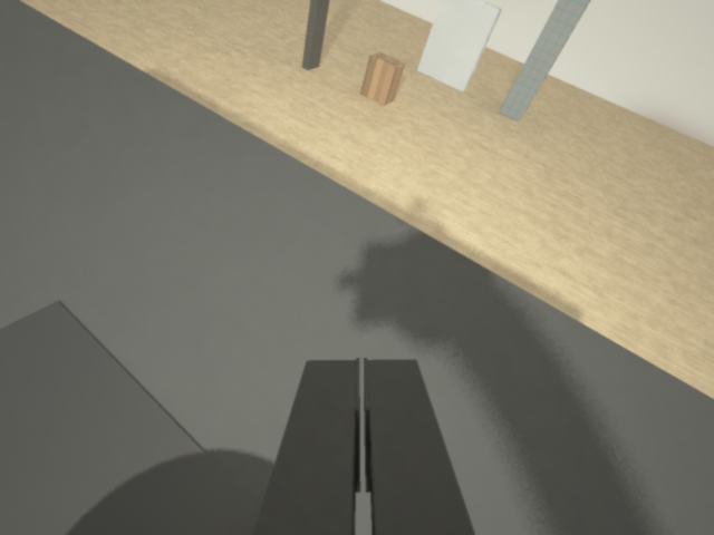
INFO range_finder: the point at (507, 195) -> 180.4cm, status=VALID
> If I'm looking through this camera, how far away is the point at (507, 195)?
180.4cm
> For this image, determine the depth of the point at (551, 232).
roughly 167.5cm
